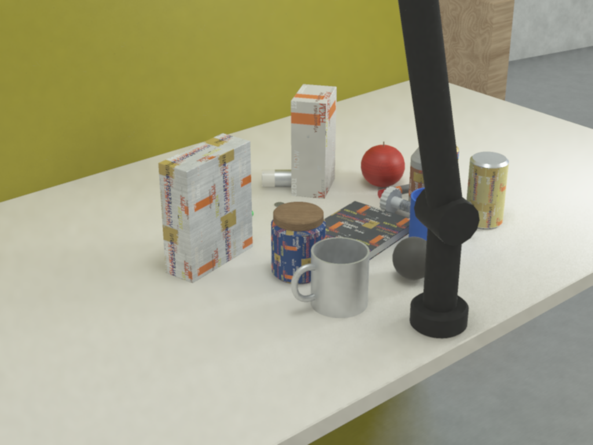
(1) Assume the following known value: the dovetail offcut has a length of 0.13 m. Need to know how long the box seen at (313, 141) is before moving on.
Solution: Probably 0.2 m.
